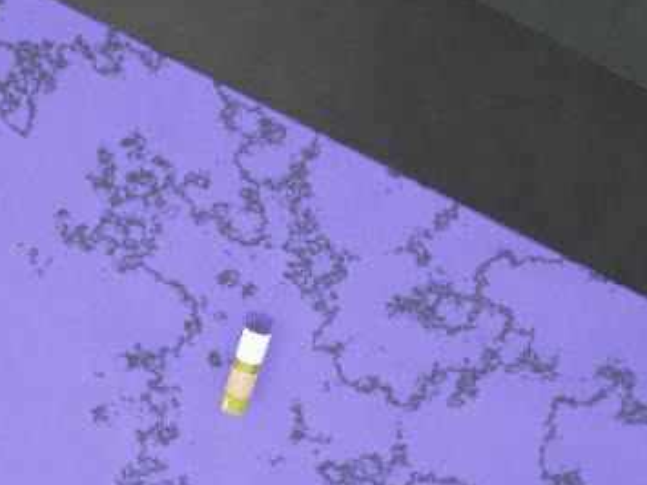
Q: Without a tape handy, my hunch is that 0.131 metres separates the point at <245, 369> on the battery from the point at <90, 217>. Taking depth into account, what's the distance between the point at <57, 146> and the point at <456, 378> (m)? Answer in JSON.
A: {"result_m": 0.346}
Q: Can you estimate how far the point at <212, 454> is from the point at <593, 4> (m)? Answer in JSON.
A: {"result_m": 0.837}
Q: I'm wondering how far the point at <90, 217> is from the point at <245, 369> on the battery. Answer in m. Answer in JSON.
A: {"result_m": 0.163}
